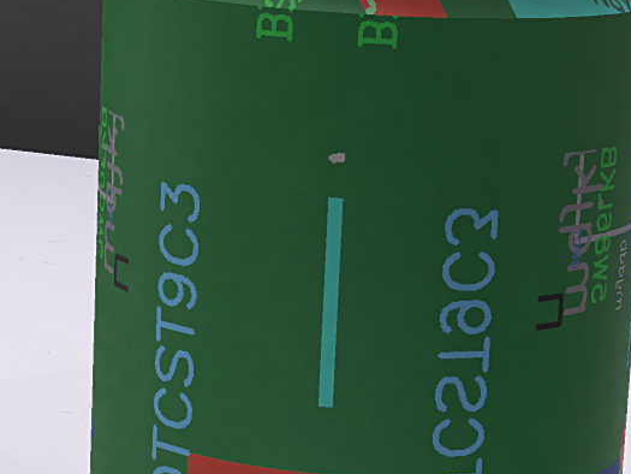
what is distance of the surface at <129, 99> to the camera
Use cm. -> approx. 34.2 cm
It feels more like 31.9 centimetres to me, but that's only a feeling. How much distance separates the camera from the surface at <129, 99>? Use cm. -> approx. 34.2 cm
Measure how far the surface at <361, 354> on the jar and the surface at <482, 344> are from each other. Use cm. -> approx. 1.6 cm
